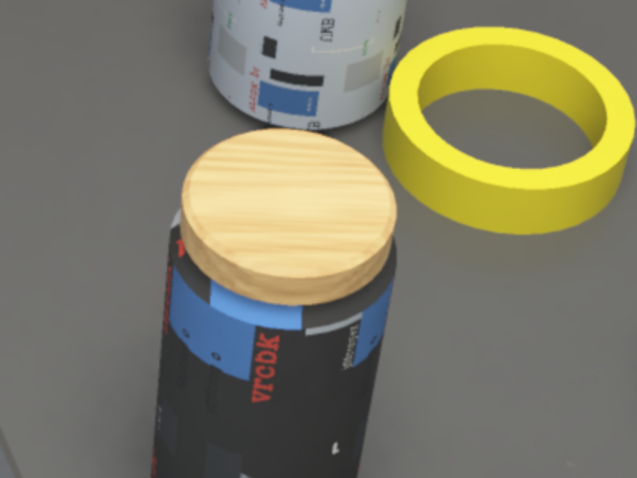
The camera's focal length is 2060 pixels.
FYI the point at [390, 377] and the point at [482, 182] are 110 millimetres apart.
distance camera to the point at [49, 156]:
970 millimetres
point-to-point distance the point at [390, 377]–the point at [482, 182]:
110 millimetres
